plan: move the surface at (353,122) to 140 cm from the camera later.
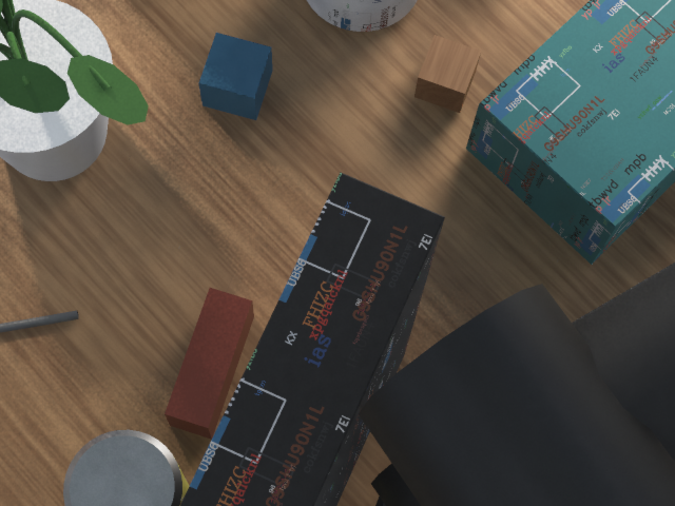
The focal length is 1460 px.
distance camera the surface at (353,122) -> The z-distance from the camera to the surface at (353,122) is 100.2 cm.
